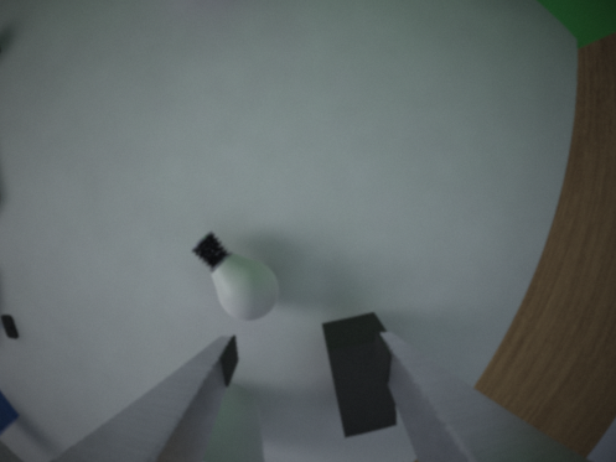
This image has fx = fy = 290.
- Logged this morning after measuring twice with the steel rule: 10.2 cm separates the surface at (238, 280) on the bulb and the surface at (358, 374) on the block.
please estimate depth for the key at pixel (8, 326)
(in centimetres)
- 20.1 cm
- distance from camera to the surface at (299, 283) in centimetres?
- 21.1 cm
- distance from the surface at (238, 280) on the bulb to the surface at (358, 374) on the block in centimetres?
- 10.2 cm
